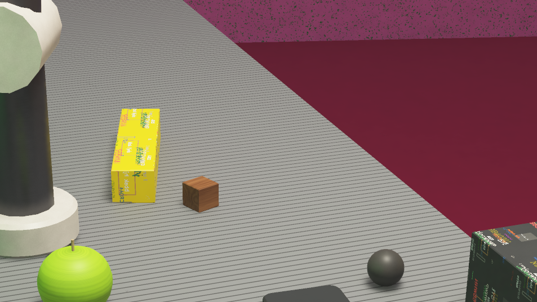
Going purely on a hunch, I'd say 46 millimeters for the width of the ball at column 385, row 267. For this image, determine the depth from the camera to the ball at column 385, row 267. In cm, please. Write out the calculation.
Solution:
Physical span ≈ 3.3 cm
Edges: (369, 276), (401, 259)
Span in the image = √((401 − 369)² + (276 − 259)²) = 36 px
Focal length ≈ 1180 px
Depth = focal length × physical span / span in the image = 1180 × 3.3 / 36 = 108.2 cm
